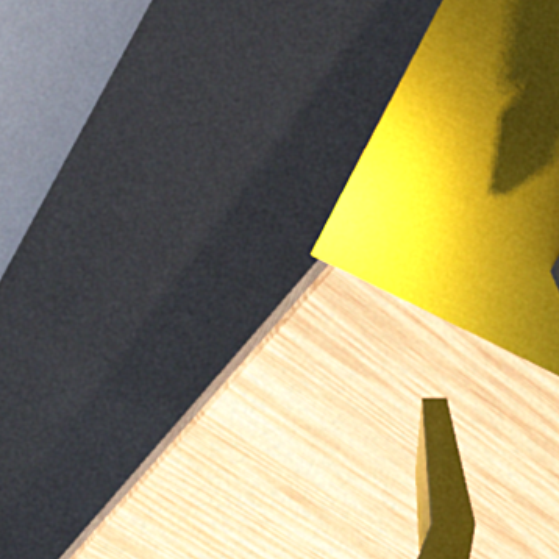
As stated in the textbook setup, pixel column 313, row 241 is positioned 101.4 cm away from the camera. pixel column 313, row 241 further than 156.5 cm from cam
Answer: Nope.
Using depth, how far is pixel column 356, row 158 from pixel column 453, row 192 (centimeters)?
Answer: 77.5 cm.
